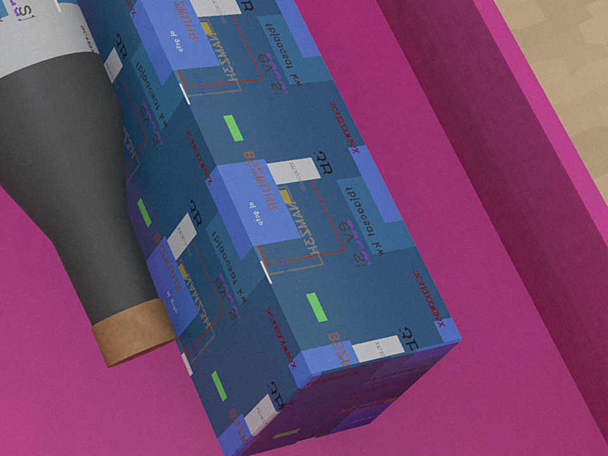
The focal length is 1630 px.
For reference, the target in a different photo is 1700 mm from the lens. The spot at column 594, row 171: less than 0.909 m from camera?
yep
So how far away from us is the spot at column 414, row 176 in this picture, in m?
0.714 m
